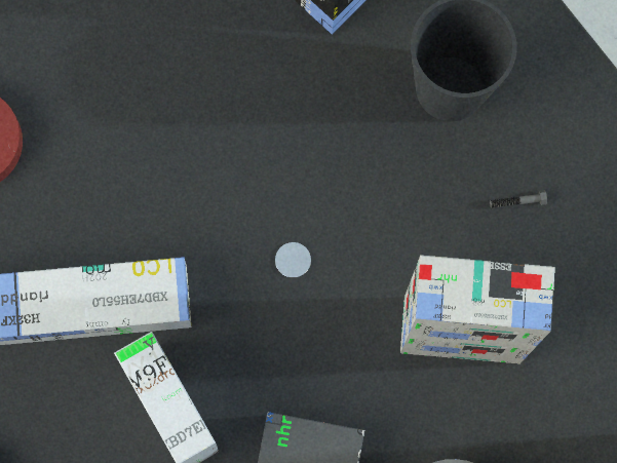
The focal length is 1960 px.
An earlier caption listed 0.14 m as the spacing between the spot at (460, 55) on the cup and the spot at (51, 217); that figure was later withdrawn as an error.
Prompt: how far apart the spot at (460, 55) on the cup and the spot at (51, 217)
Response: ~0.32 m

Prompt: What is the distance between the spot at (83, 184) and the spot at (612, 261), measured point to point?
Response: ~0.39 m

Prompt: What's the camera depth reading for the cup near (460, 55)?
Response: ~1.43 m

